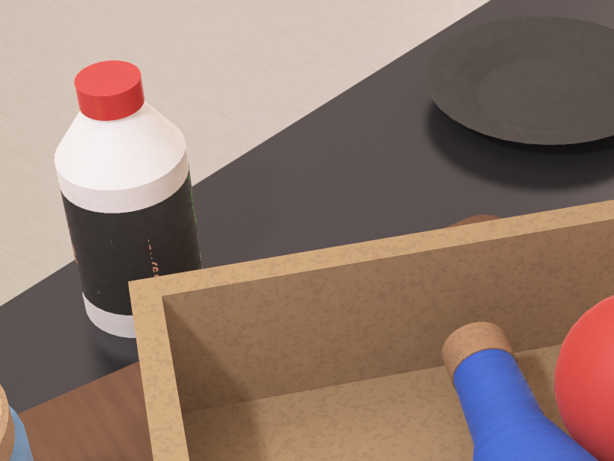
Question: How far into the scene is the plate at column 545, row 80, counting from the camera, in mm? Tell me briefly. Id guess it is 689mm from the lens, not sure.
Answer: The z-distance from the camera to the plate at column 545, row 80 is 824mm.

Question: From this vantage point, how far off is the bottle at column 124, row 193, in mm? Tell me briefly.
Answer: The camera sees the bottle at column 124, row 193 at a depth of 616mm.

